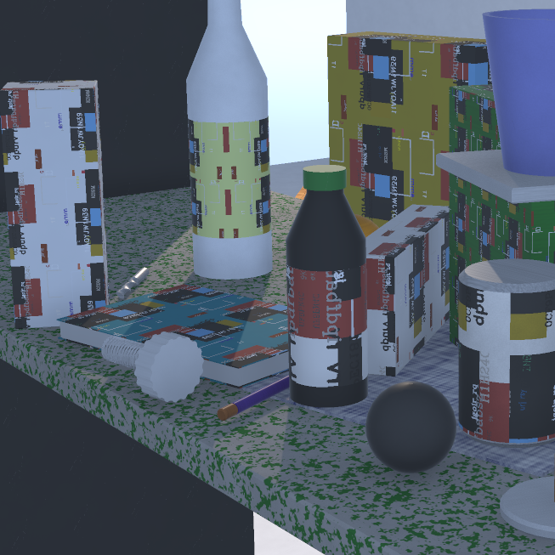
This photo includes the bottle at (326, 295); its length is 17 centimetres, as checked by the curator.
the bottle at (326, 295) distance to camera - 99 centimetres
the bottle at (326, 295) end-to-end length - 17 centimetres
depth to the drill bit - 133 centimetres
